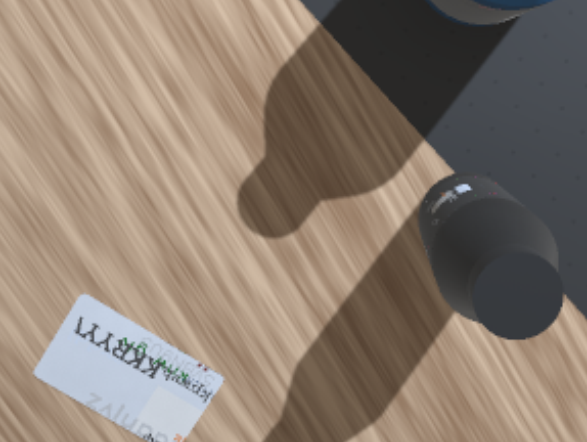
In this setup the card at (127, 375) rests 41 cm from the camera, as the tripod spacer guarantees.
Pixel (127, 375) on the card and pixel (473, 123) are 22.2 cm apart.
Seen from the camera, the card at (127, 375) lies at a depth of 41 cm.
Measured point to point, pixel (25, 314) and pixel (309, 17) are 21 cm apart.
